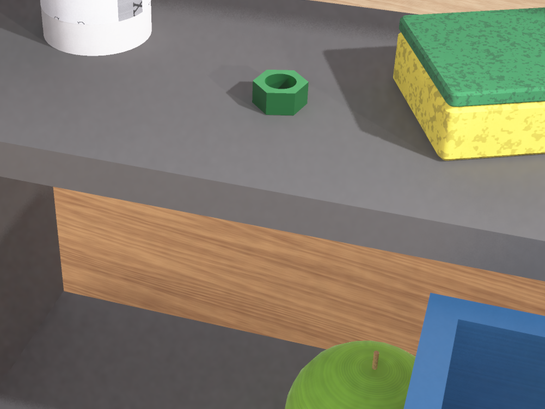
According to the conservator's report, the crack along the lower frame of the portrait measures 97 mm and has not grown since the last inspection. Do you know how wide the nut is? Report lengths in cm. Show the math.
Distance ~ 40.6 cm
Edge pixels: (253, 91), (307, 93)
Span in pixels = sqrt((307 - 253)**2 + (93 - 91)**2) = 54 px
Focal length ~ 1020 px
Real span = distance * span in pixels / focal length = 40.6 * 54 / 1020 = 2.1 cm
